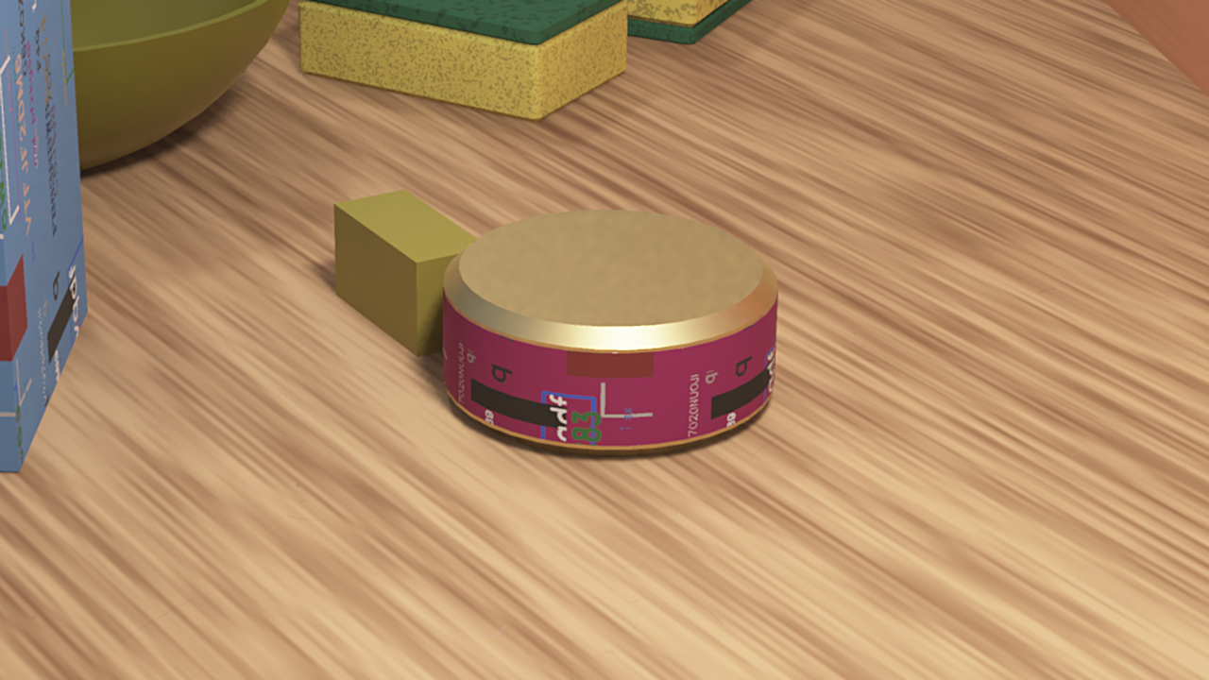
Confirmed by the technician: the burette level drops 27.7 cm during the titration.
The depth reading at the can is 73.9 cm.
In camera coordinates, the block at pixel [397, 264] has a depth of 80.5 cm.
